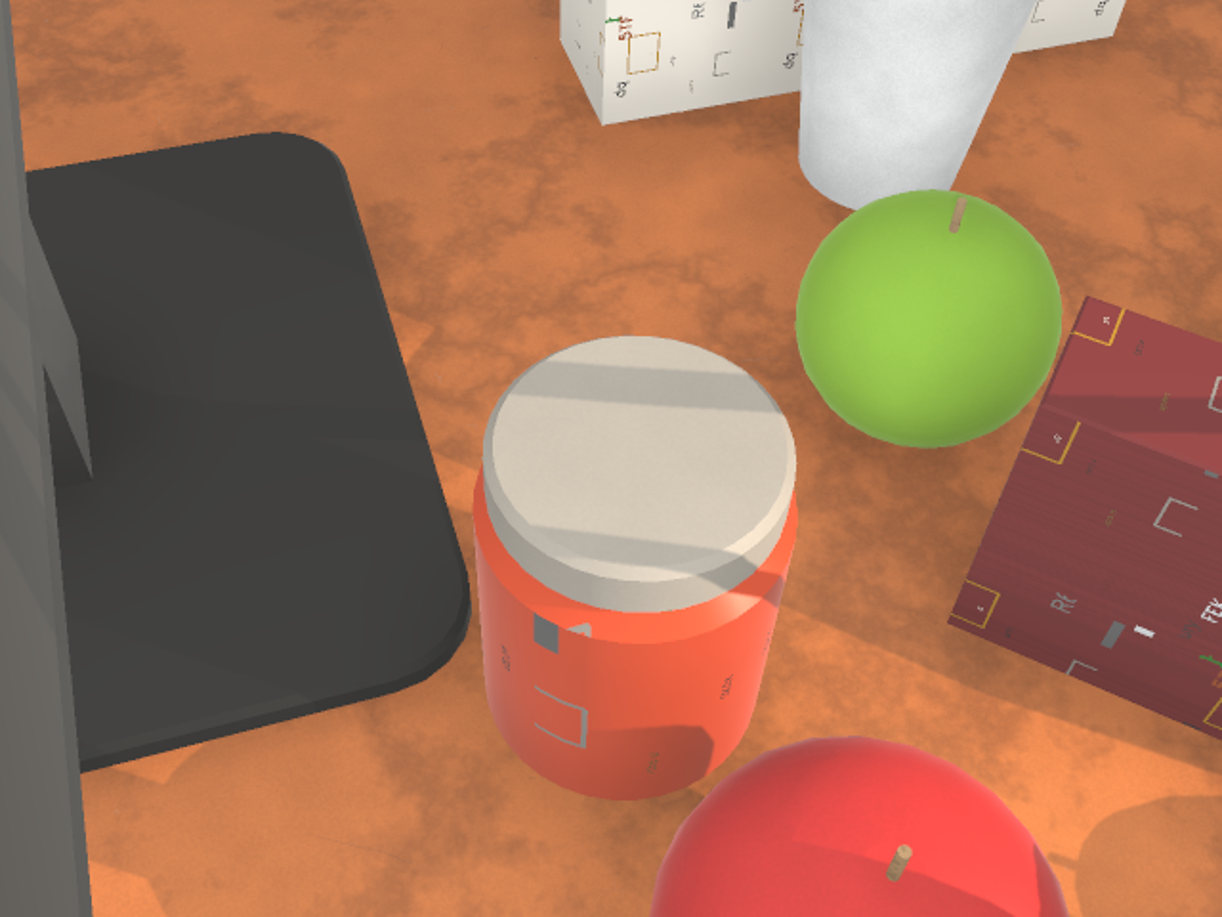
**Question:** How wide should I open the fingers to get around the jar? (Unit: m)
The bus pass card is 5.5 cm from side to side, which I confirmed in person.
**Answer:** 0.064 m

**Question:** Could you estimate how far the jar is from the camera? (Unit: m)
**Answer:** 0.26 m from the camera.

